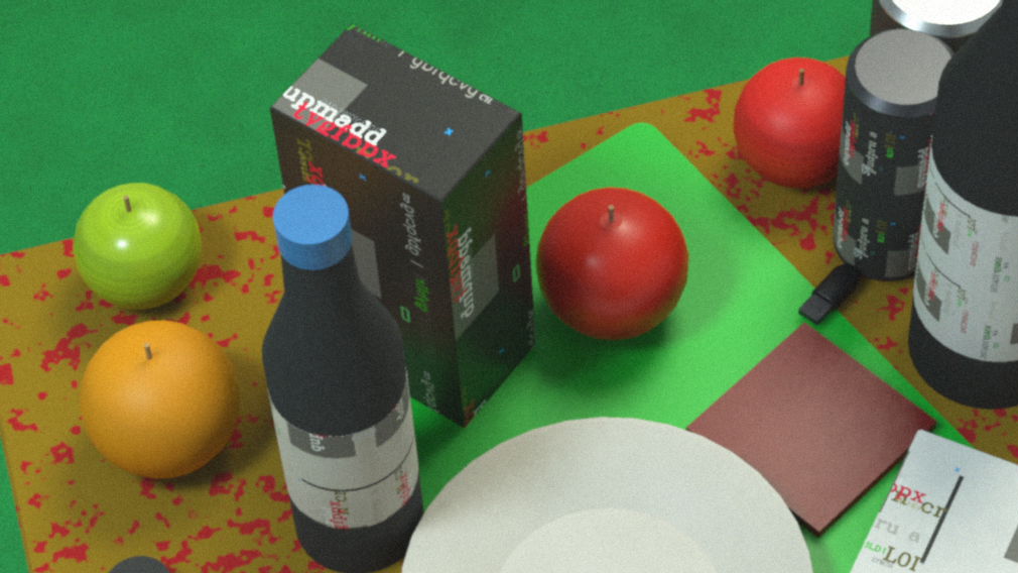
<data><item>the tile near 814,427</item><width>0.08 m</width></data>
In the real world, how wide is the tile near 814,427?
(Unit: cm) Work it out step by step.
Actual span ≈ 8.0 cm, as given
There's nothing to calculate: the width is 8.0 cm.
